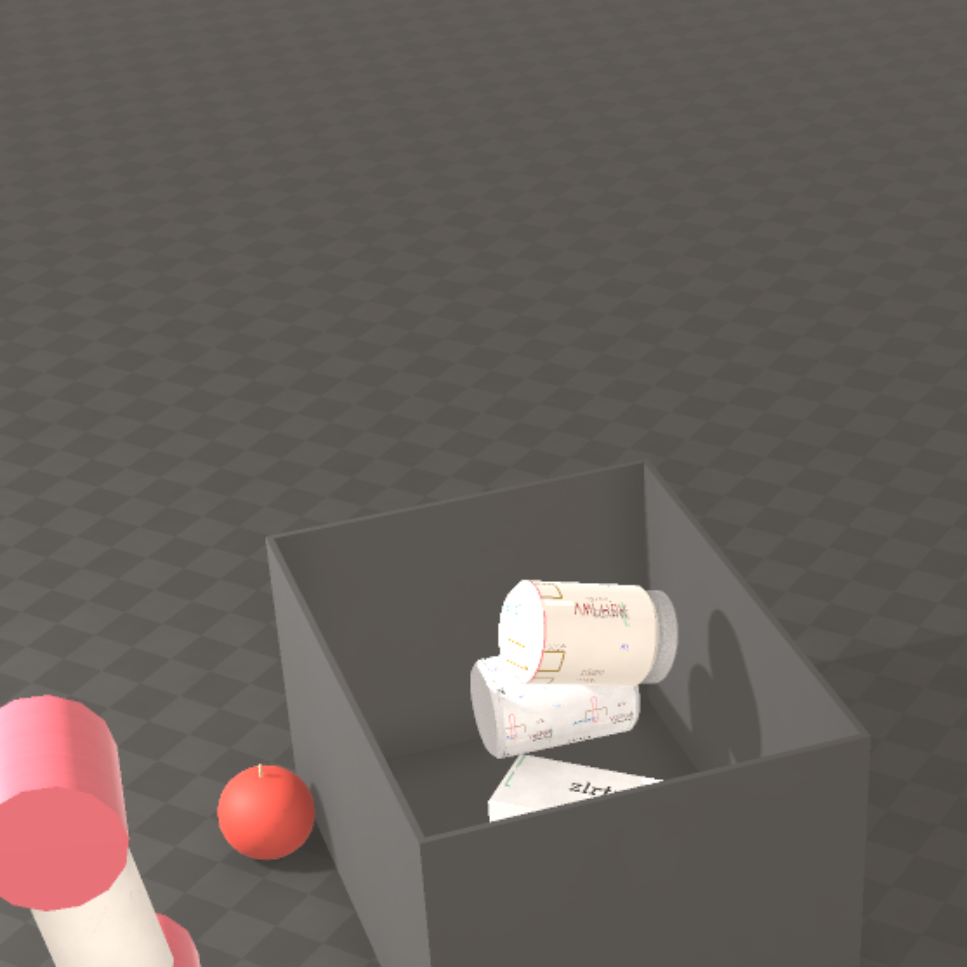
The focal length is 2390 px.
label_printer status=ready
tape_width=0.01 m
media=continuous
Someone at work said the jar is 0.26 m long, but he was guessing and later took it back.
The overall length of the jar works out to 0.13 m.
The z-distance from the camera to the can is 1.73 m.
